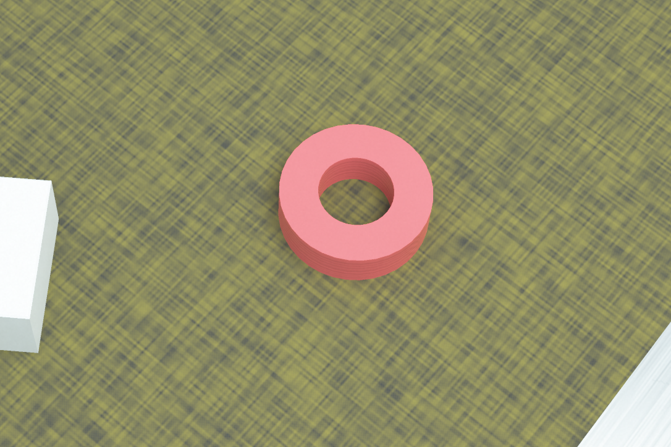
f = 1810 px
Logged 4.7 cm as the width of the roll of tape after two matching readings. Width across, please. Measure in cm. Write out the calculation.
Physical size = 4.7 cm (given)
No estimate is needed, so the answer is 4.7 cm.
